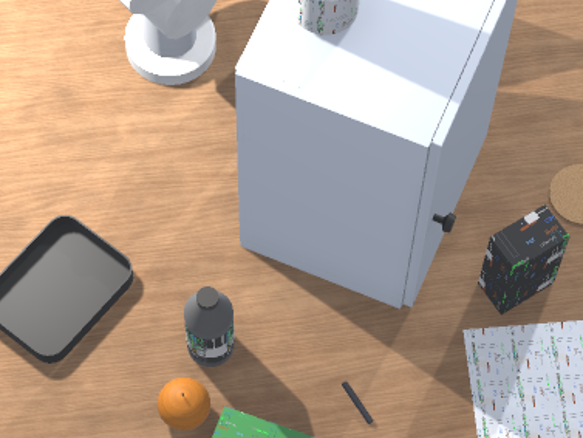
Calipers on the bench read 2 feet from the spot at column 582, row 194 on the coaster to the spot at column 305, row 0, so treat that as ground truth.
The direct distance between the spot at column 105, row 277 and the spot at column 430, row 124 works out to 2 feet.
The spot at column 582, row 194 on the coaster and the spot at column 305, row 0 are 2 feet apart.
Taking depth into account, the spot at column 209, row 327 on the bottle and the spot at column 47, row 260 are 1 foot apart.
